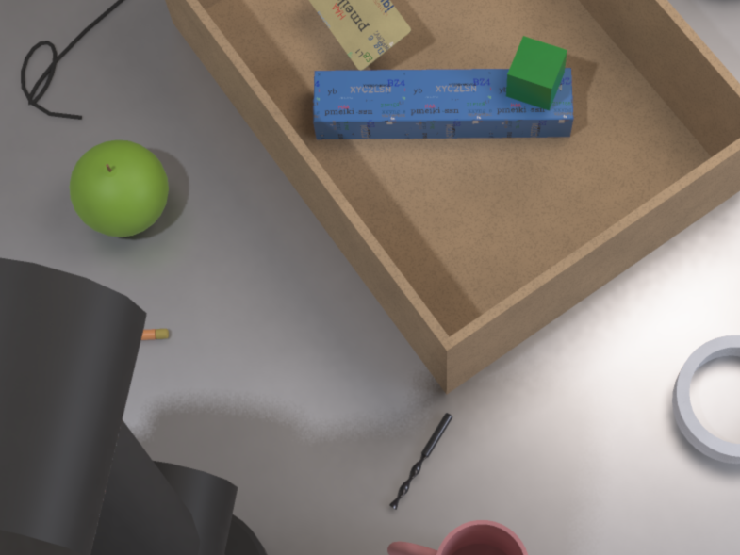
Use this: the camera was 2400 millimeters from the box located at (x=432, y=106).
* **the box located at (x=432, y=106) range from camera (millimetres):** 2400
